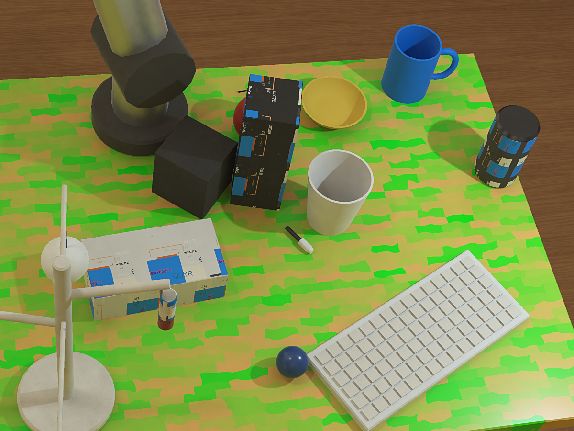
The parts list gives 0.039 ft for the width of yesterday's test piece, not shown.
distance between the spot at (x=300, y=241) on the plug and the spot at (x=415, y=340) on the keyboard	0.7 ft
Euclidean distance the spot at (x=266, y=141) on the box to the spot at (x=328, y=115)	0.8 ft
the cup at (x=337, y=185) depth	5.5 ft
